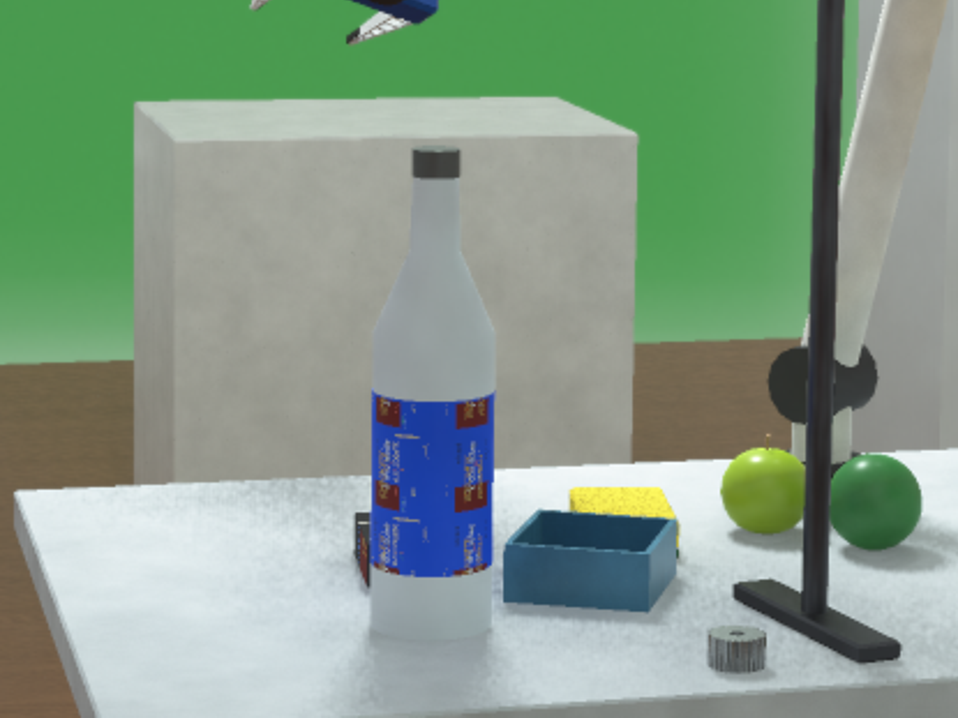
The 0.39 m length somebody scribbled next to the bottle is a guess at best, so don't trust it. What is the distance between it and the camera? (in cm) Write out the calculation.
Actual size ~ 30.3 cm
Edge pixels: (431, 638), (435, 146)
Apparent size = sqrt((435 - 431)**2 + (638 - 146)**2) = 492 px
Focal length ~ 3150 px
Depth = focal length * actual size / apparent size = 3150 * 30.3 / 492 = 194.0 cm
